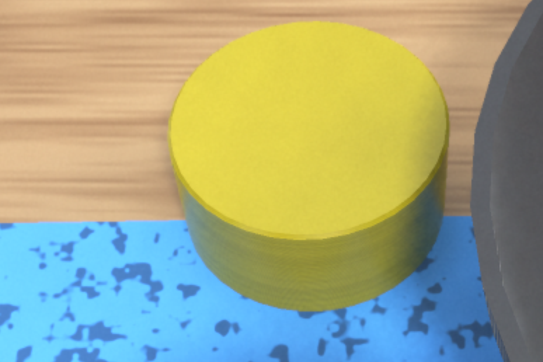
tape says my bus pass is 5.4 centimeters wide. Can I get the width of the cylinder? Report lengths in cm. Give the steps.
Distance from the camera ≈ 24.2 cm
Edges: (173, 166), (446, 166)
Size in the image = 446 - 173 = 273 px
Focal length ≈ 1210 px
True size = distance from the camera * size in the image / focal length = 24.2 * 273 / 1210 = 5.5 cm
